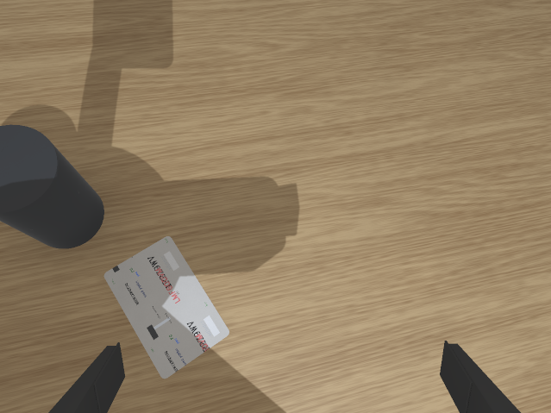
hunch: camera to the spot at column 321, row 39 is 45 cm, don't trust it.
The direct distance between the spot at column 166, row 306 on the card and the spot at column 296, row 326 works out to 9.4 cm.
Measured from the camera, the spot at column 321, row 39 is 37.6 cm away.
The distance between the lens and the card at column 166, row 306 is 28.6 cm.
